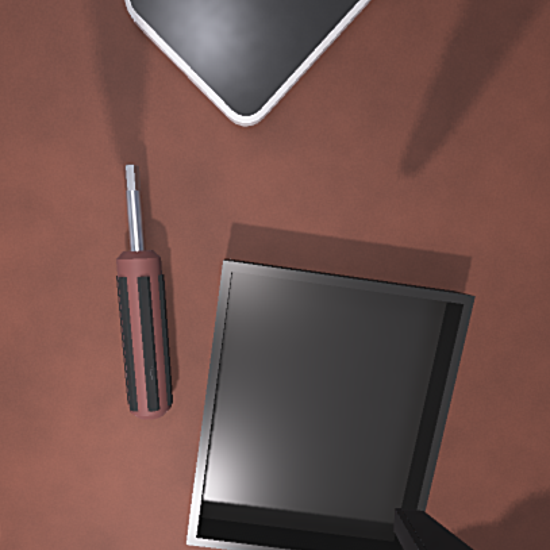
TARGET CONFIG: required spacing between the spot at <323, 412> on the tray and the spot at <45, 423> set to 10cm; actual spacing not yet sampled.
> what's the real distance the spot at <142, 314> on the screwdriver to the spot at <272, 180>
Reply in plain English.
In the real scene, the spot at <142, 314> on the screwdriver and the spot at <272, 180> are separated by 7.8cm, point to point.
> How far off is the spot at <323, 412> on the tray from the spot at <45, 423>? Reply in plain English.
Taking depth into account, the spot at <323, 412> on the tray and the spot at <45, 423> are 12.9cm apart.
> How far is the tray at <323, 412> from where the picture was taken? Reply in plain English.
The distance from the camera to the tray at <323, 412> is 19.2cm.
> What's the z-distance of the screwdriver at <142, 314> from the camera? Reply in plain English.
The range from the camera to the screwdriver at <142, 314> is 16.7cm.
